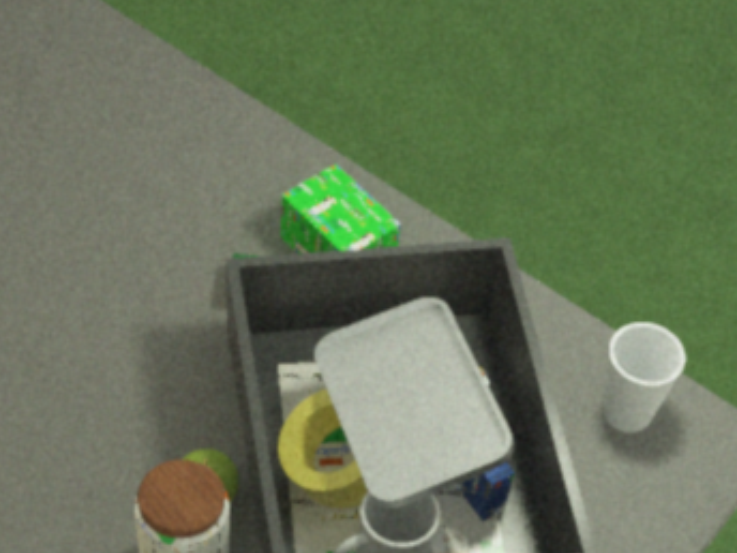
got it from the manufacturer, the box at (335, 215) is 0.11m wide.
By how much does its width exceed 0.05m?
0.06m
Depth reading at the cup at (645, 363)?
Around 1.83m
